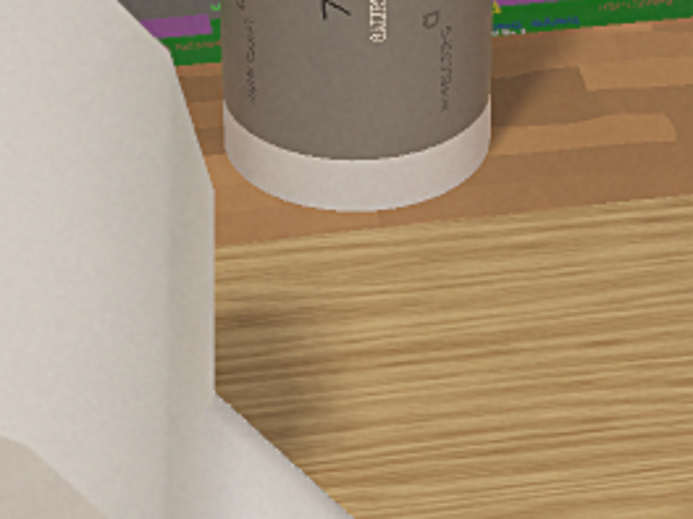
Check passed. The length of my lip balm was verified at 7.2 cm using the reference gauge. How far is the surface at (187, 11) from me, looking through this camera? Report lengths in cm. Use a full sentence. The depth of the surface at (187, 11) is 246.1 cm.
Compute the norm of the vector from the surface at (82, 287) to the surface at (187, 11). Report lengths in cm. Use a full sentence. Going straight from the surface at (82, 287) to the surface at (187, 11) covers 195.8 cm.
